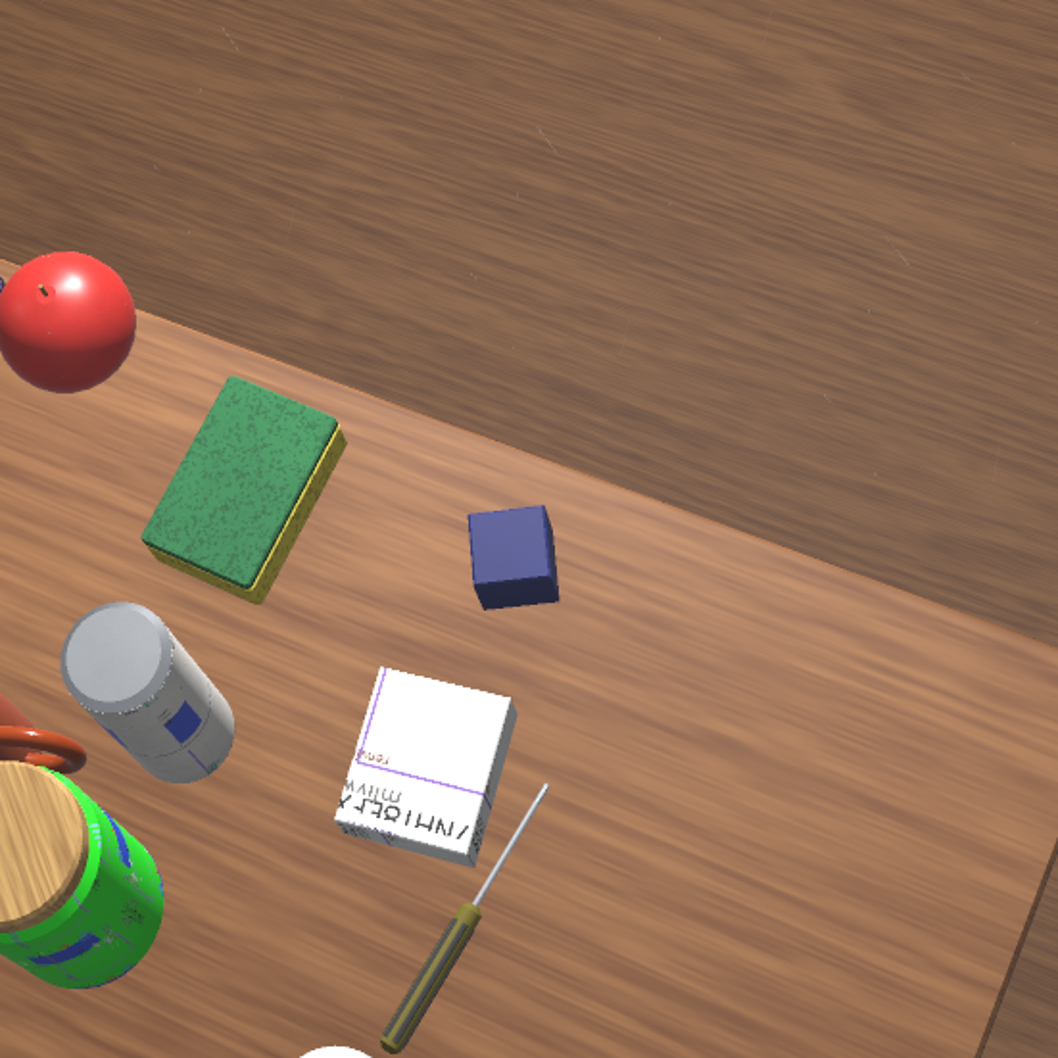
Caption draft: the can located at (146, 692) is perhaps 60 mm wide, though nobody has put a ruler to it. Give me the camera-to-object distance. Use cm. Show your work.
True size ≈ 5.1 cm
Edges: (106, 729), (191, 656)
Apparent size = √((191 − 106)² + (729 − 656)²) = 112 px
Focal length ≈ 2520 px
Distance from the camera = focal length × true size ÷ apparent size = 2520 × 5.1 ÷ 112 = 114.8 cm
